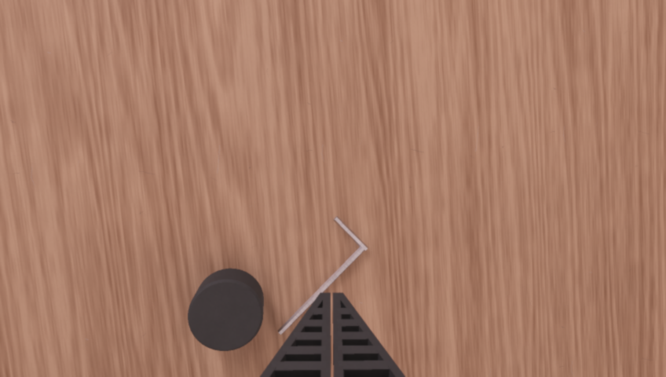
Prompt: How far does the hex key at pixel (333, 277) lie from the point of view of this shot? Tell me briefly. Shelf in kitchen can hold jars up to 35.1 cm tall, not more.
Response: The range from the camera to the hex key at pixel (333, 277) is 24.8 cm.

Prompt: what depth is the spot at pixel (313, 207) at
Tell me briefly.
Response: Measured from the camera, the spot at pixel (313, 207) is 24.7 cm away.

